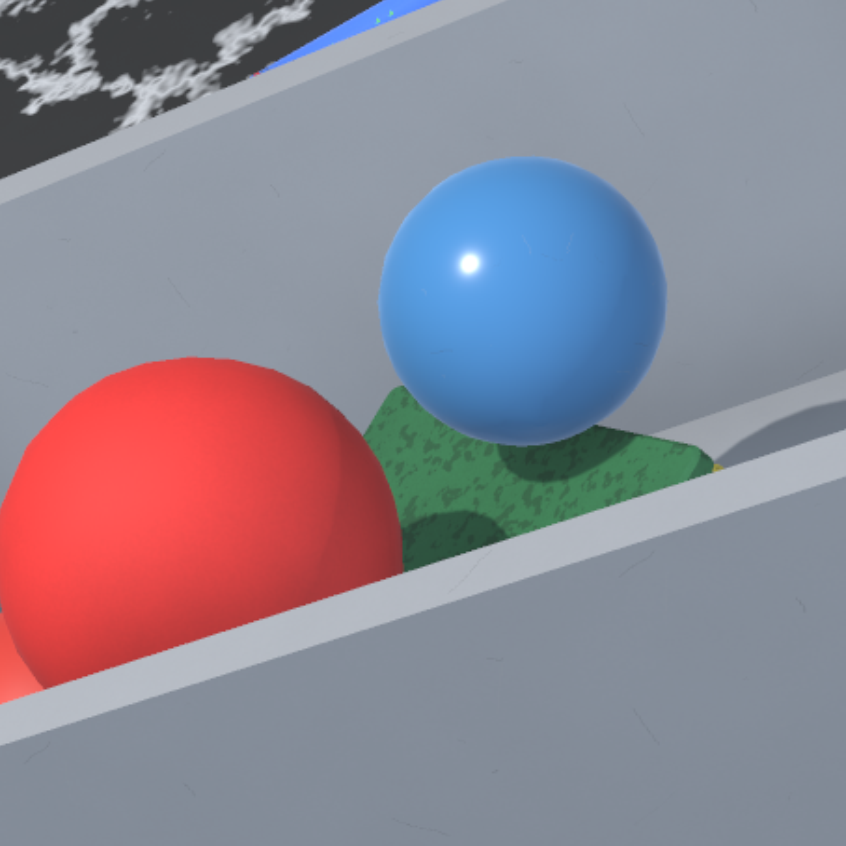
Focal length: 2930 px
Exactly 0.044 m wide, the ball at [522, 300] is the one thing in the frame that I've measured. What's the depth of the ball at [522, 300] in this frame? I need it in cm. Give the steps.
Physical size = 4.4 cm (from the question)
Endpoints: (379, 300), (666, 300)
Apparent size = 666 − 379 = 287 px
Distance = focal length × physical size / apparent size = 2930 × 4.4 / 287 = 44.9 cm
